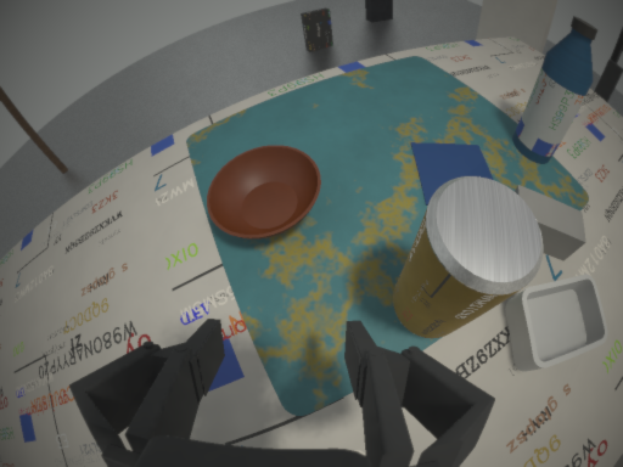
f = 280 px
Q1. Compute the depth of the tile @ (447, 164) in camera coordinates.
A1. About 28.6 cm from the camera.

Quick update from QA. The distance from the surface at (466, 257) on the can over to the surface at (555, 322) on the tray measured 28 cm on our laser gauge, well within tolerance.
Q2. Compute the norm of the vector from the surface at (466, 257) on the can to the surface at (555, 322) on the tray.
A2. It comes to 28 cm.

